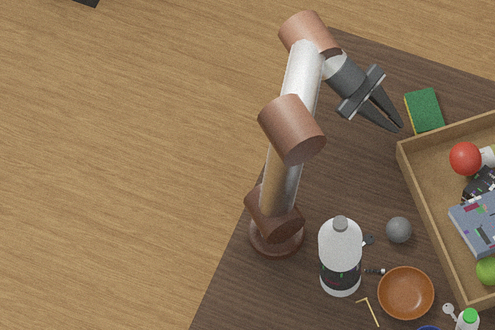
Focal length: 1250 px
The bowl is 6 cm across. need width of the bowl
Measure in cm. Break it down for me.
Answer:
Physical size = 6.0 cm (given)
Answer: 6.0 cm
